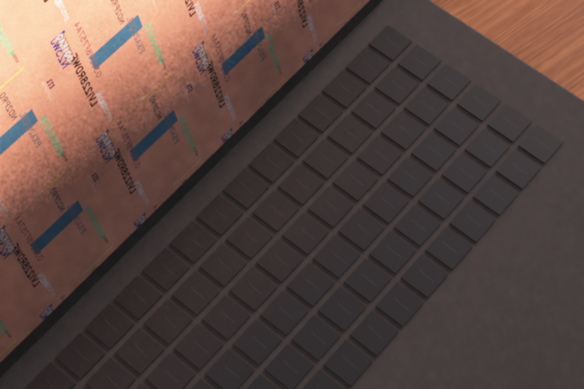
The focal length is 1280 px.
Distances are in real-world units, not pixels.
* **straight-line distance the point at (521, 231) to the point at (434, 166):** 2 inches
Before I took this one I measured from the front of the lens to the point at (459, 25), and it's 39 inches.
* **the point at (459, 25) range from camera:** 39 inches
